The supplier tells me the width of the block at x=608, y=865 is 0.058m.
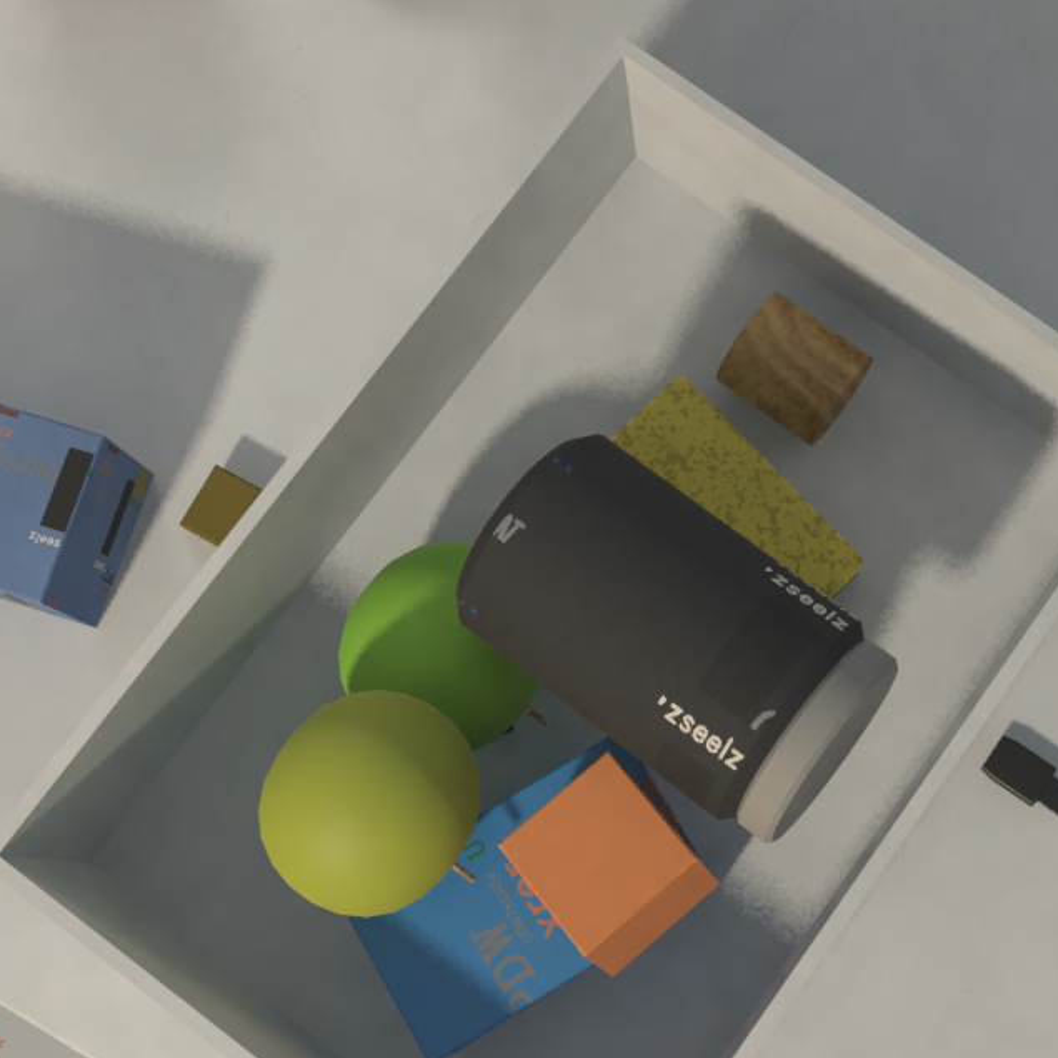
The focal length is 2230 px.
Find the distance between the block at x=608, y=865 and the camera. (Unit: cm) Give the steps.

Physical span = 5.8 cm (from the question)
Opposite edges: (552, 912), (664, 818)
Span in the image = sqrt((664 - 552)^2 + (912 - 818)^2) = 146 px
Depth = focal length * physical span / span in the image = 2230 * 5.8 / 146 = 88.6 cm
